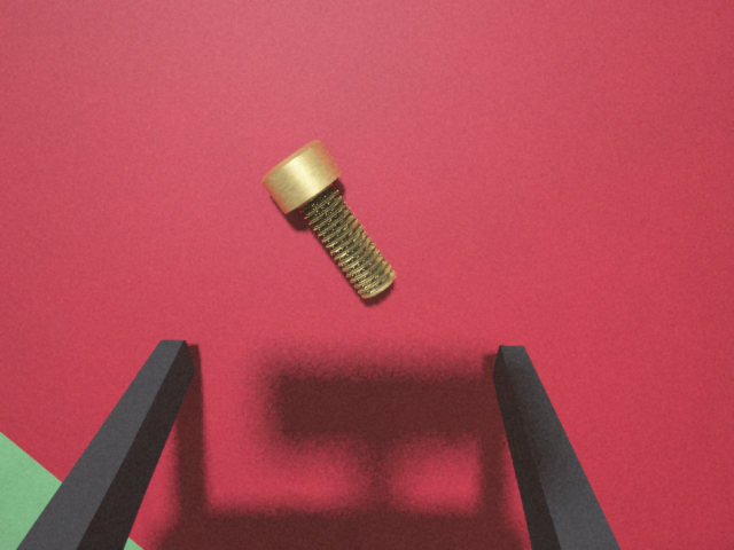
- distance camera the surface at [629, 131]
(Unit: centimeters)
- 13.7 centimetres
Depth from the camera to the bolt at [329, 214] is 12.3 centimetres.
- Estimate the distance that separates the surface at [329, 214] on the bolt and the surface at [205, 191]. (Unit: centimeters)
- 3.7 centimetres
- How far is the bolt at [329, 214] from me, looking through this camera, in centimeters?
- 12.3 centimetres
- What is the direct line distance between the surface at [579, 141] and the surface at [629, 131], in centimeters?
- 1.5 centimetres
